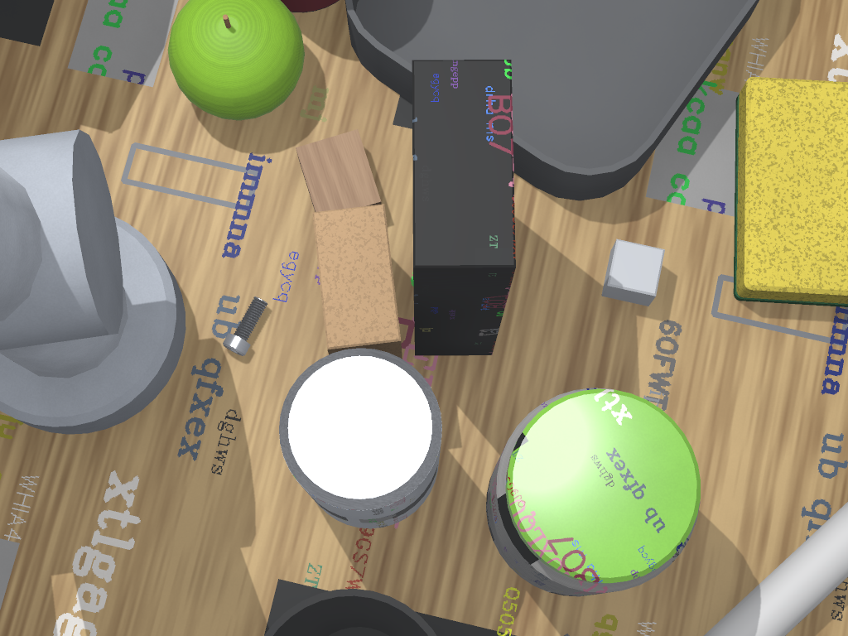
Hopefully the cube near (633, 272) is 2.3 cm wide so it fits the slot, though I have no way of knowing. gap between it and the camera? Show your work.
Real span ≈ 2.6 cm
Endpoints: (607, 267), (659, 278)
Span in the image = √((659 - 607)² + (278 - 267)²) = 53 px
Focal length ≈ 1390 px
Distance = focal length × real span / span in the image = 1390 × 2.6 / 53 = 68.2 cm
